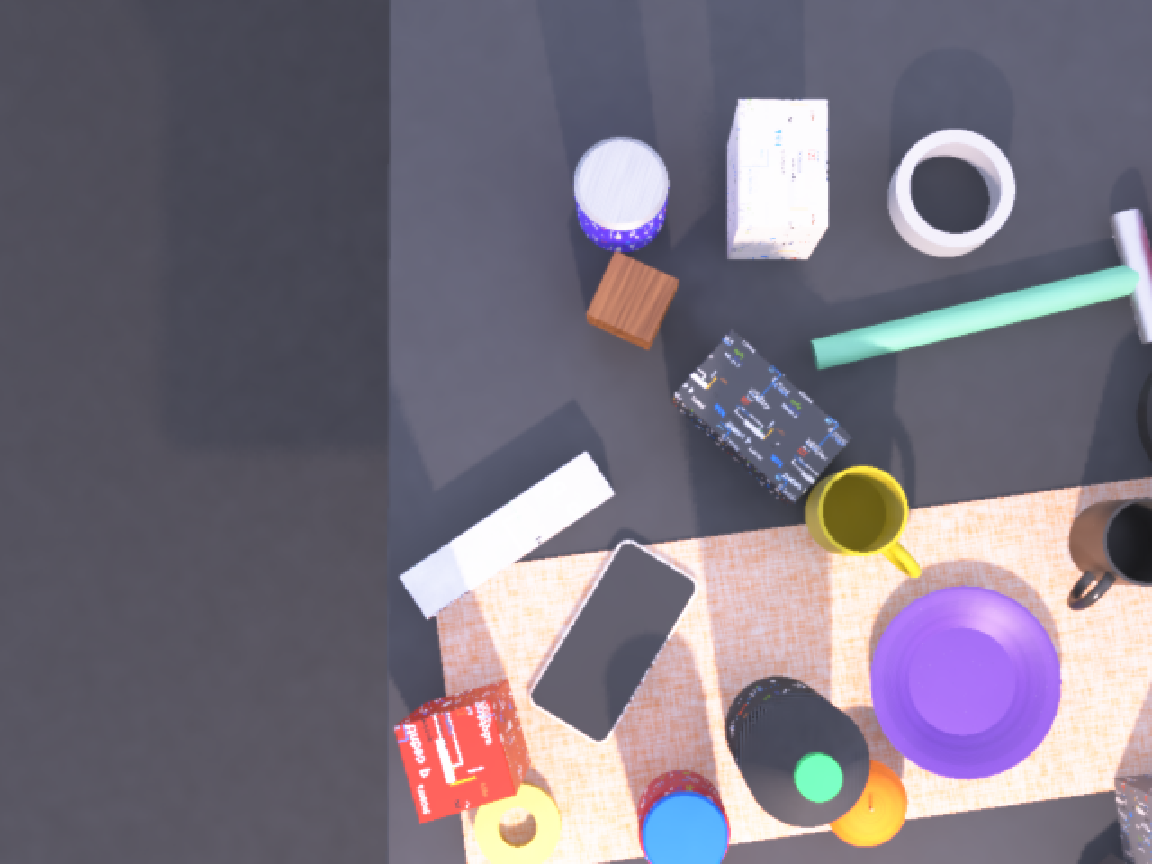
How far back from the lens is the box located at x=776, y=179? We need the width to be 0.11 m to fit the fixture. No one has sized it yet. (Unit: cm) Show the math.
Real size ≈ 7.8 cm
Edges: (728, 179), (827, 179)
Size in the image = 827 − 728 = 99 px
Focal length ≈ 1760 px
Depth = focal length × real size / size in the image = 1760 × 7.8 / 99 = 138.7 cm
